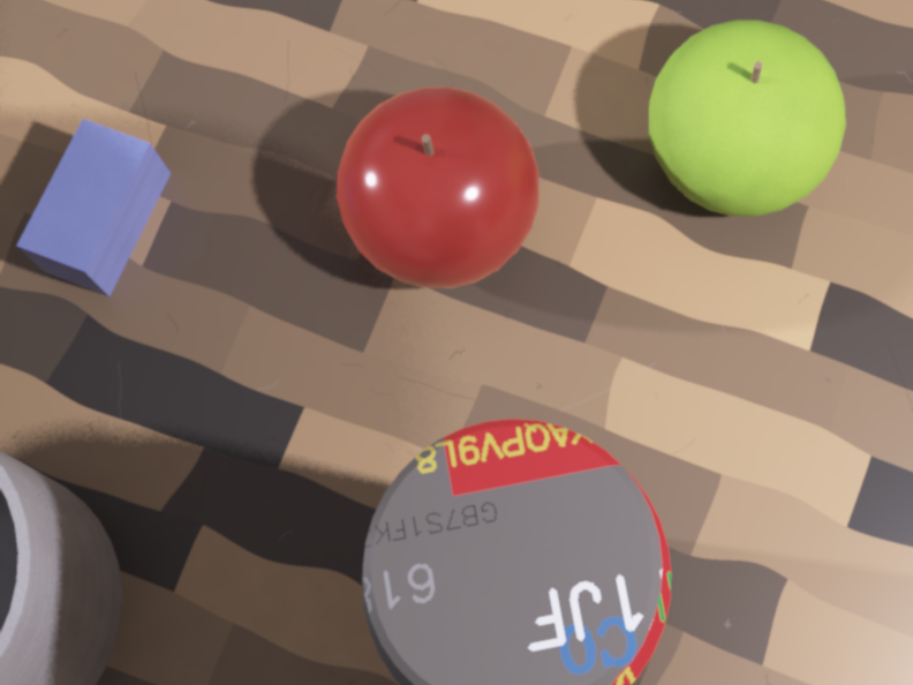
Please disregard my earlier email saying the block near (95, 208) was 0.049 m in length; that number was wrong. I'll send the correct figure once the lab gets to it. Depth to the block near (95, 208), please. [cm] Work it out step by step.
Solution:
True span ≈ 4.9 cm
Edges: (60, 276), (130, 136)
Span in the image = √((130 − 60)² + (276 − 136)²) = 157 px
Focal length ≈ 1570 px
Distance from the camera = focal length × true span / span in the image = 1570 × 4.9 / 157 = 49.0 cm
